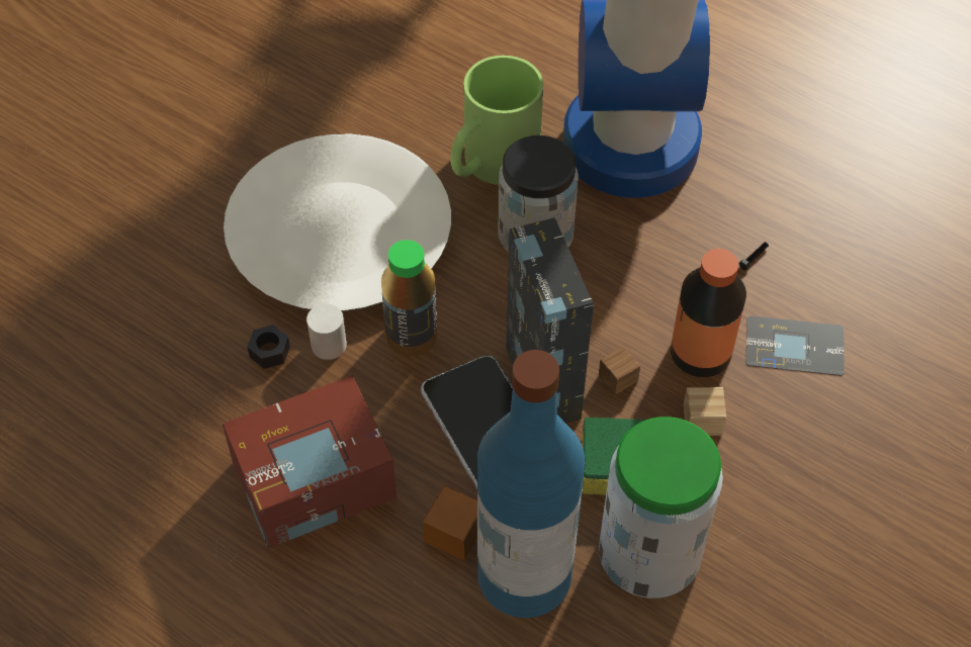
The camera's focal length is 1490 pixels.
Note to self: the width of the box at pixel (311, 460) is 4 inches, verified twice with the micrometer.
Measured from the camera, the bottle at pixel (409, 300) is 43 inches away.
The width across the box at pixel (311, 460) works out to 4 inches.
